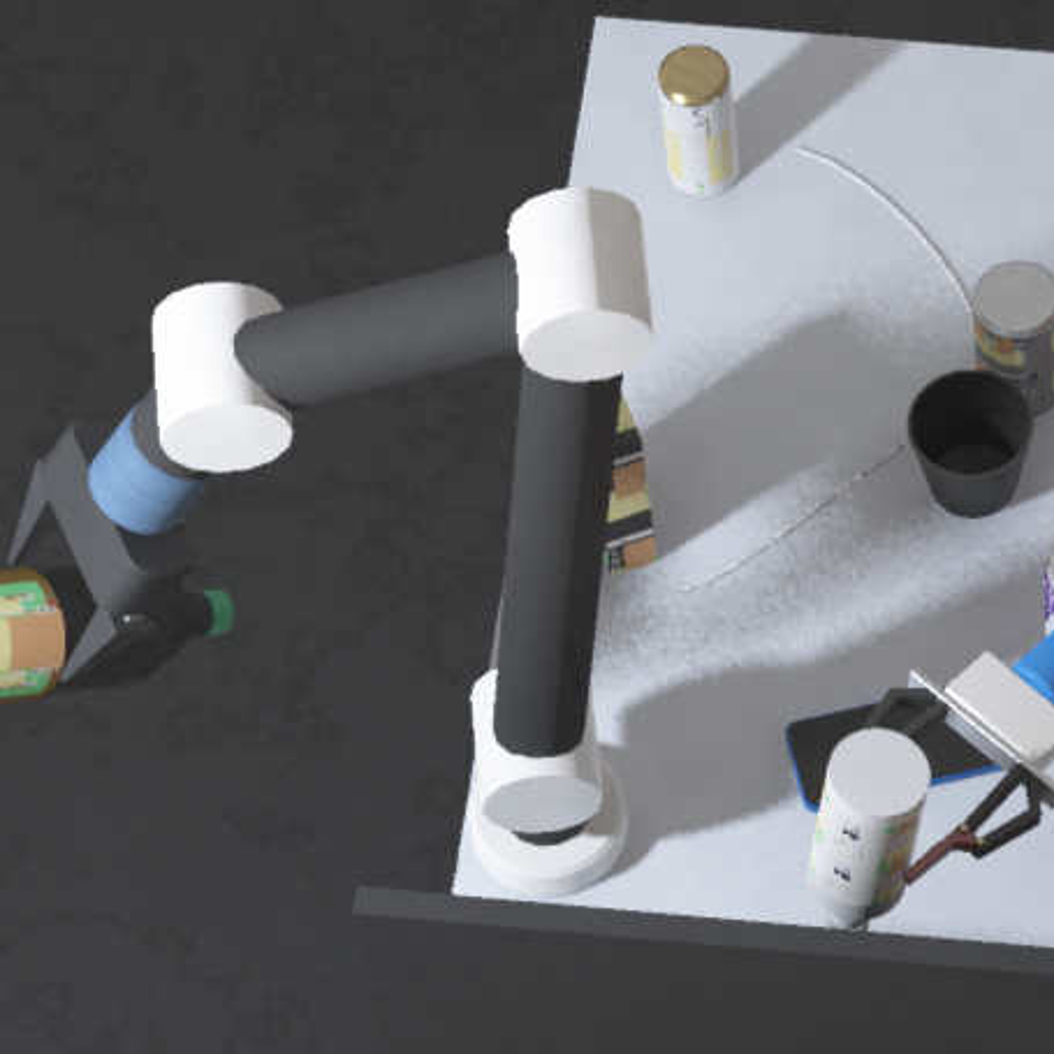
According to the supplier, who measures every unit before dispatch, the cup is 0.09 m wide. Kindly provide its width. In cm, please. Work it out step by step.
Real size: about 9.0 cm (from the question)
So the width is 9.0 cm.
